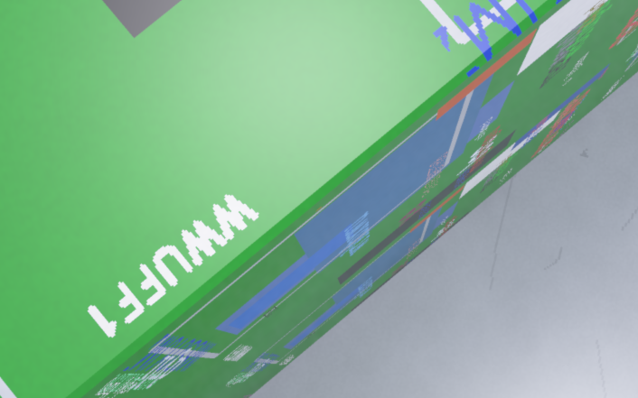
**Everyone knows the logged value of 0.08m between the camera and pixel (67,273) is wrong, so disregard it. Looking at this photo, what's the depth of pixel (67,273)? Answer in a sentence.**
The camera sees pixel (67,273) at a depth of 0.11m.

